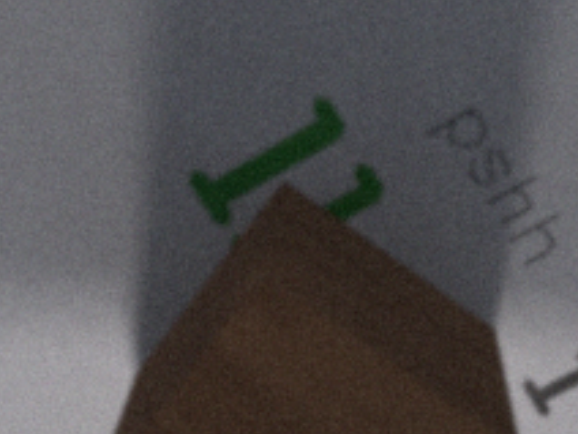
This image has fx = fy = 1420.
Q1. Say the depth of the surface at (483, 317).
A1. about 206 mm

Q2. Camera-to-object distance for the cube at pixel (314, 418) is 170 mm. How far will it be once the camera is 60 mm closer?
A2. 110 mm

